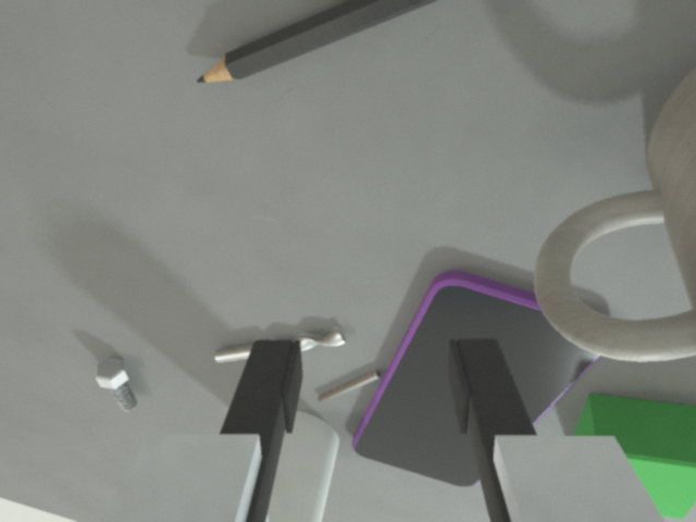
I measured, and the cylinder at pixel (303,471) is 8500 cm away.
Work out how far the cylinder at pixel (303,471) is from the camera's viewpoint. I think there's been a mix-up: it looks like 30.2 cm, not 8500 cm.
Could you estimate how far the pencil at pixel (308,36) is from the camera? around 16.5 cm
